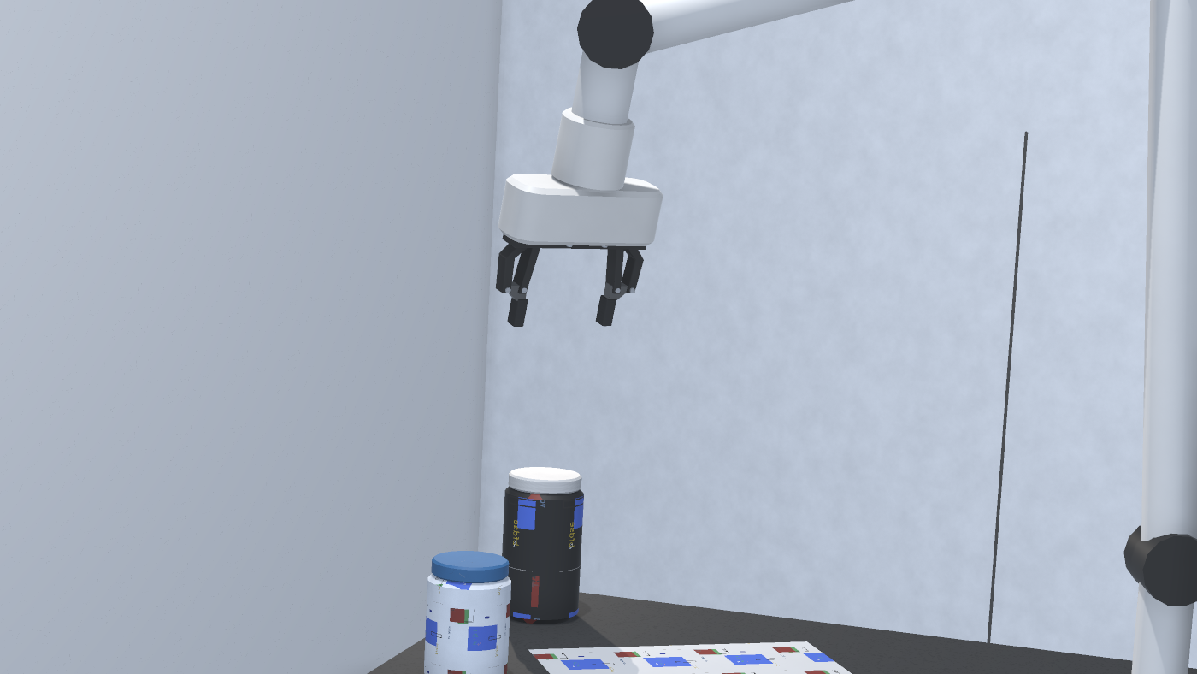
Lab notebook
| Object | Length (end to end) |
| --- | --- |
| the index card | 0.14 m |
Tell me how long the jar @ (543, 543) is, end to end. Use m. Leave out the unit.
0.16

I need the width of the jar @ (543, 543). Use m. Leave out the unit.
0.08

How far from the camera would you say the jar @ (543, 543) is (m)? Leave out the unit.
2.17

